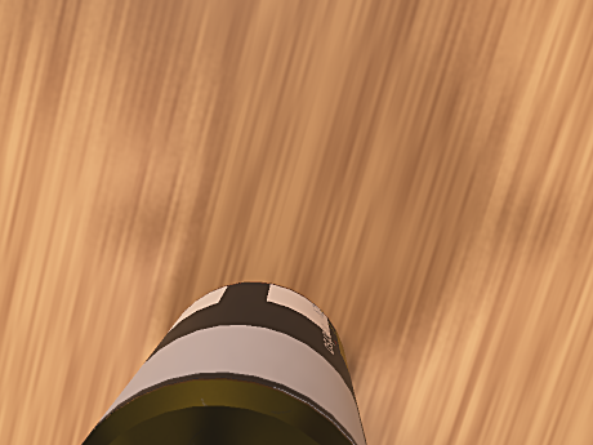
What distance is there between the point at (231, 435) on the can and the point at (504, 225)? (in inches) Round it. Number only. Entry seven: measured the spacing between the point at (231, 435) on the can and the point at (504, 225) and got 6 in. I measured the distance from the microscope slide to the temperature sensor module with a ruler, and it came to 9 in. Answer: 6
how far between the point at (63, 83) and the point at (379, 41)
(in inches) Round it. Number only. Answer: 5
